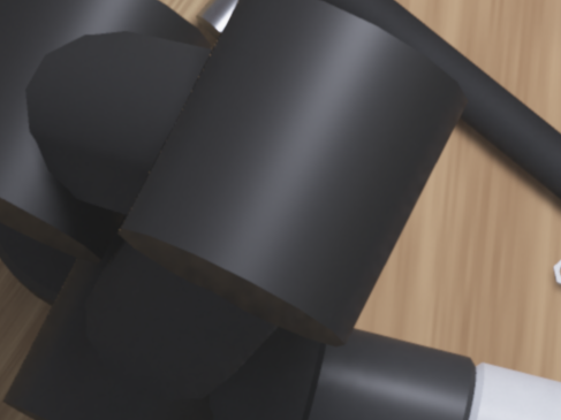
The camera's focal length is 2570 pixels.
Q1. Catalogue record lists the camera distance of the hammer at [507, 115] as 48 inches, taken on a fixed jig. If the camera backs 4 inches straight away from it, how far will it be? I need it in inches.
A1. 52 inches

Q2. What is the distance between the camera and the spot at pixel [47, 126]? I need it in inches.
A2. 39.1 inches

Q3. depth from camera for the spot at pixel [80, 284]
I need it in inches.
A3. 42.8 inches

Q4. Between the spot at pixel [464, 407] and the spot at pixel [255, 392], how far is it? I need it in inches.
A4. 3.5 inches

